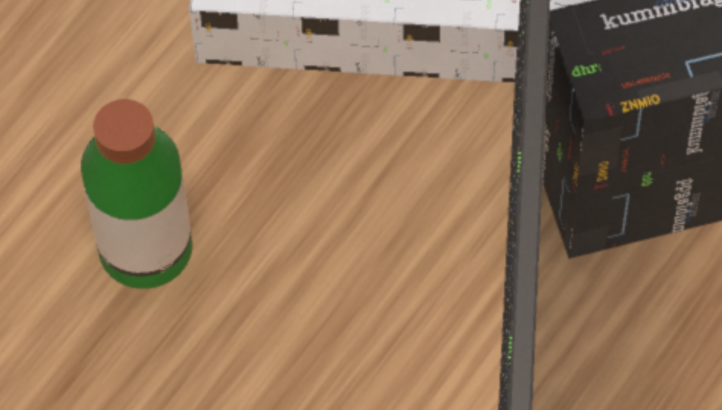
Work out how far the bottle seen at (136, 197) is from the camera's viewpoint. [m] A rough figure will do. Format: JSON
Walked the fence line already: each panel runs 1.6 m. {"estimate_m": 1.4}
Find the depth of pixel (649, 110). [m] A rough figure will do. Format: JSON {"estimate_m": 1.4}
